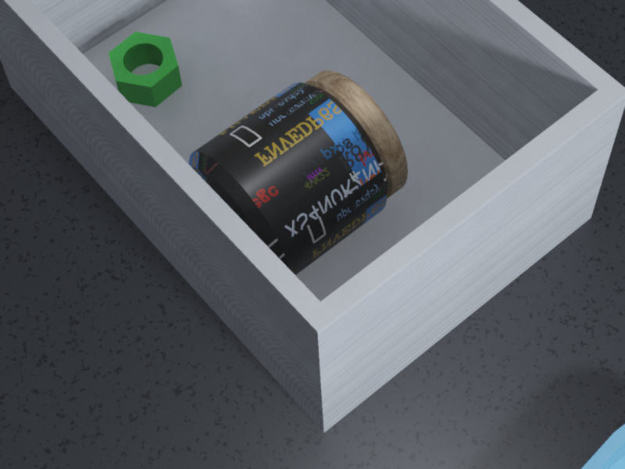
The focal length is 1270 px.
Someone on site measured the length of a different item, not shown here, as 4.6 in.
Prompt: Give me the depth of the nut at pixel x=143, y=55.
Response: Maybe 30.8 in.

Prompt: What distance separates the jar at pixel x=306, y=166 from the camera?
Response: Maybe 25.6 in.

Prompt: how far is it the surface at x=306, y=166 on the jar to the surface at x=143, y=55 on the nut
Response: 7.2 in

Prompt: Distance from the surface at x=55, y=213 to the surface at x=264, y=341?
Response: About 6.5 in apart.

